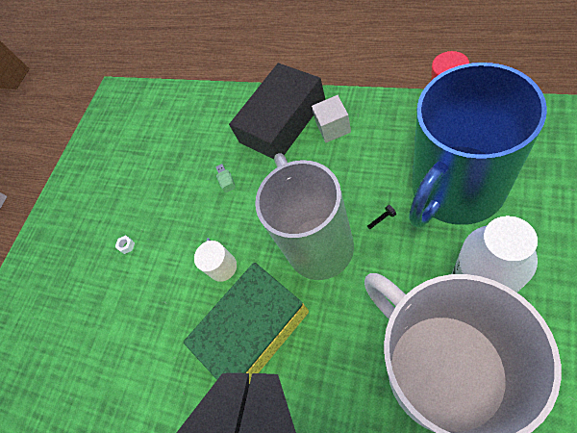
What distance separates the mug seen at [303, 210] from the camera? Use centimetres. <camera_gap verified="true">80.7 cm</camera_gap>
80.7 cm
